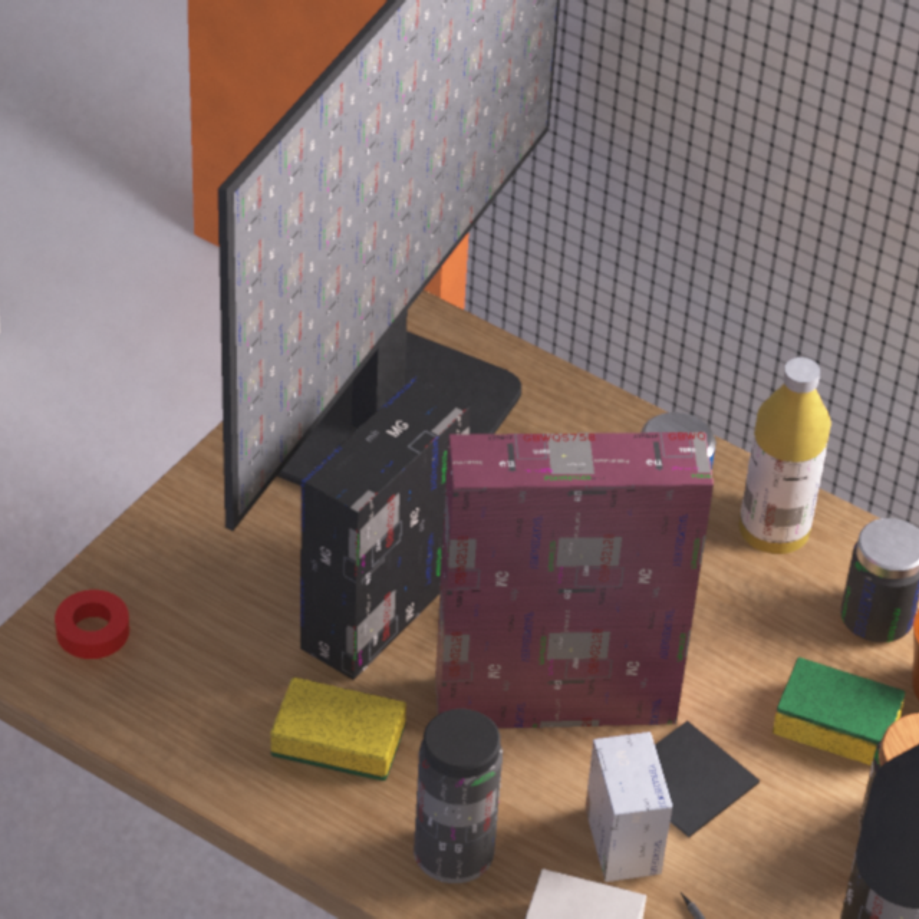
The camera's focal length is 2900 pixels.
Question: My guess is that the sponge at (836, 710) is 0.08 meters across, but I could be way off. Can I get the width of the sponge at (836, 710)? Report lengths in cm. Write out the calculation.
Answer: Distance ~ 243.1 cm
Edge pixels: (782, 693), (886, 727)
Apparent size = sqrt((886 - 782)**2 + (727 - 693)**2) = 109 px
Actual size = distance * apparent size / focal length = 243.1 * 109 / 2900 = 9.1 cm
